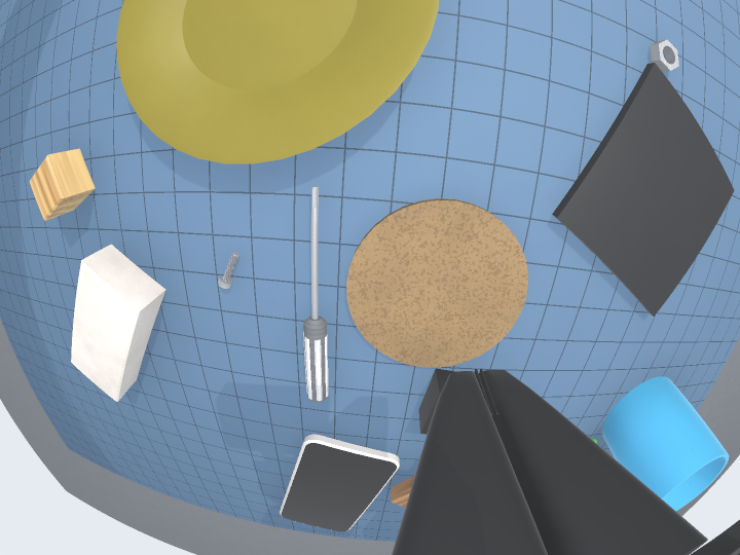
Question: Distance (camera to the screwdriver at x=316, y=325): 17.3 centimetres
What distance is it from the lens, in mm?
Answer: 173 mm

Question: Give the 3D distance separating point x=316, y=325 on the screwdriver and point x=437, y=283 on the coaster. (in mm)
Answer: 66 mm

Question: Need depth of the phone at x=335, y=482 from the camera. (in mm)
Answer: 238 mm

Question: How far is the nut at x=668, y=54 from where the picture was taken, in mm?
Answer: 105 mm

